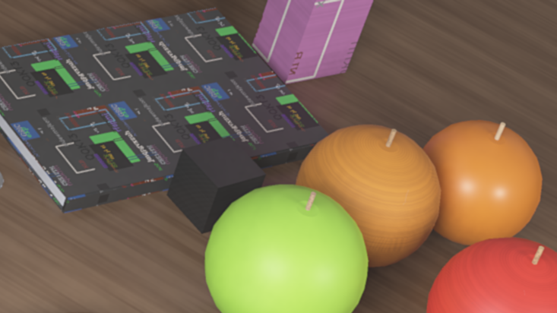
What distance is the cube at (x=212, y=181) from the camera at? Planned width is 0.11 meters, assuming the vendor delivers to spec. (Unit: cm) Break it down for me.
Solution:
Real size ≈ 4.6 cm
Edges: (178, 207), (242, 149)
Size in pixels = √((242 − 178)² + (207 − 149)²) = 86 px
Focal length ≈ 2700 px
Distance = focal length × real size / size in pixels = 2700 × 4.6 / 86 = 144.4 cm
